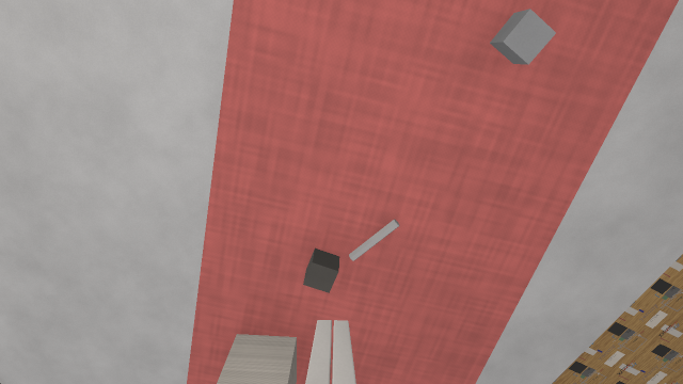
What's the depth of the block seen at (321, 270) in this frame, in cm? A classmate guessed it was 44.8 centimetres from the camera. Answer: 26.8 centimetres
